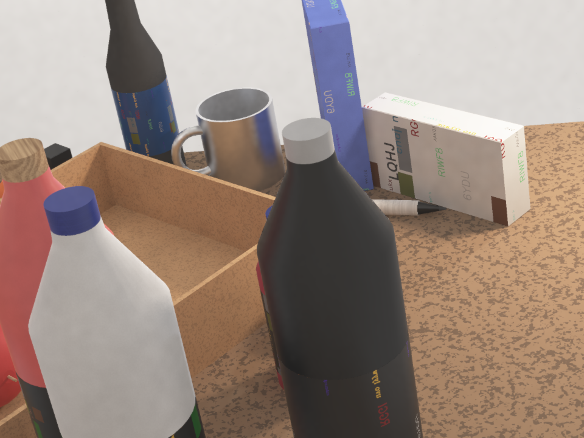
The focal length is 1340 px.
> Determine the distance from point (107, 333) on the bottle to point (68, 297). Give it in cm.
3 centimetres.
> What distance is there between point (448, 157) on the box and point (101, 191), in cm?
37 centimetres.
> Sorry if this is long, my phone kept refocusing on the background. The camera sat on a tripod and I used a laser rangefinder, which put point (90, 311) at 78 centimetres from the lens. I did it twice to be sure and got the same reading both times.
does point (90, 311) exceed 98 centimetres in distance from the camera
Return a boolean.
False
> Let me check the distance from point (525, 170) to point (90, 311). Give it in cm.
60 centimetres.
